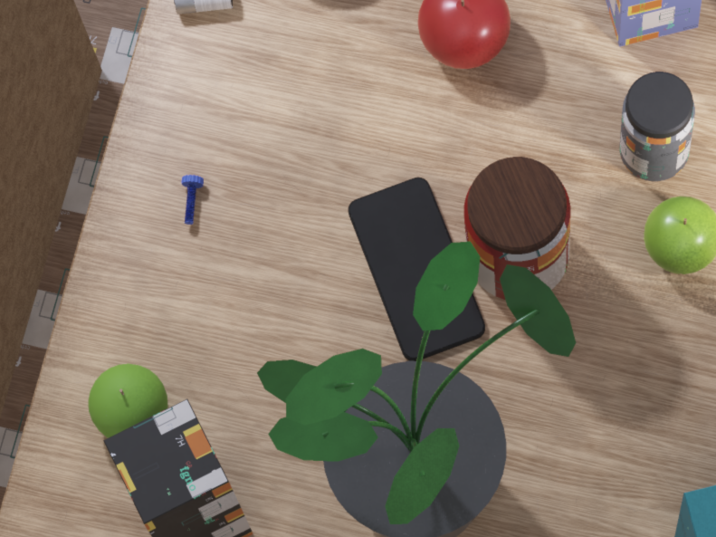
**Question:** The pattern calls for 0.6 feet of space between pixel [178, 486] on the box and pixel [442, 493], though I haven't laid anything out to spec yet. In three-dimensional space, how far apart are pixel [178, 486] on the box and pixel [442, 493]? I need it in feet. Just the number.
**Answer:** 0.7

